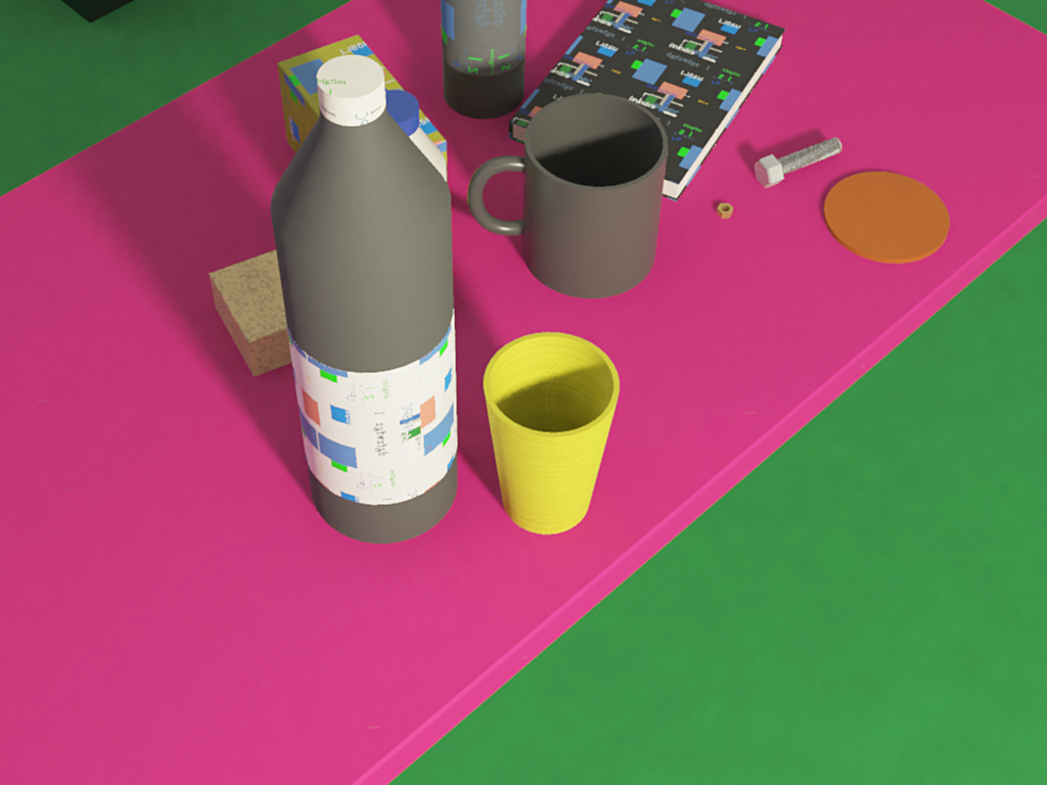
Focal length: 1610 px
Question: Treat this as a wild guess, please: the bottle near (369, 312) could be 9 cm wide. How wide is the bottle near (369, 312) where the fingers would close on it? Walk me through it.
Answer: Distance from the camera ≈ 80.9 cm
Endpoints: (285, 302), (452, 296)
Size in pixels = sqrt((452 - 285)^2 + (302 - 296)^2) = 167 px
Physical size = distance from the camera * size in pixels / focal length = 80.9 * 167 / 1610 = 8.4 cm
